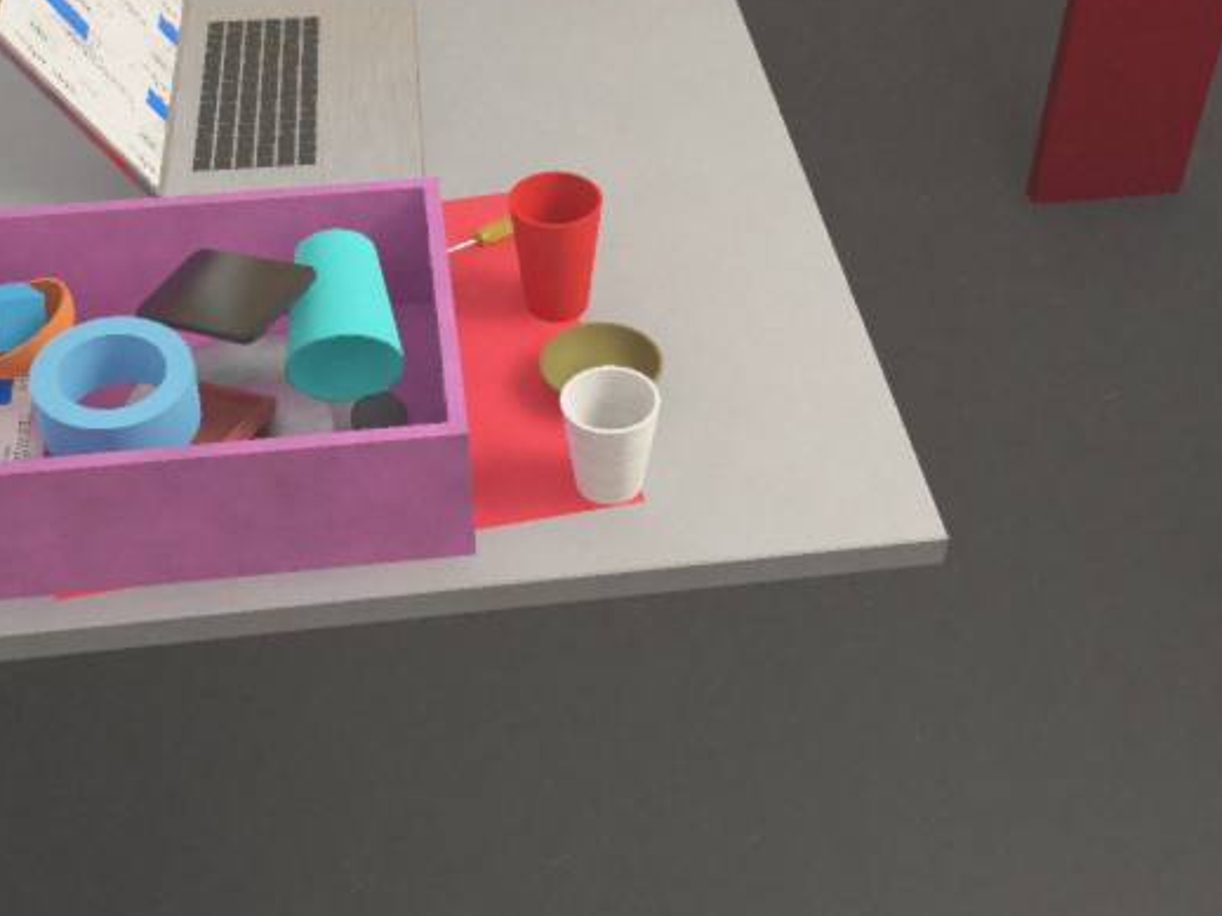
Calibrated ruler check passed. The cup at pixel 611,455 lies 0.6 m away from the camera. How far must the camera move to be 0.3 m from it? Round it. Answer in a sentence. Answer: It works out to 0.3 m.
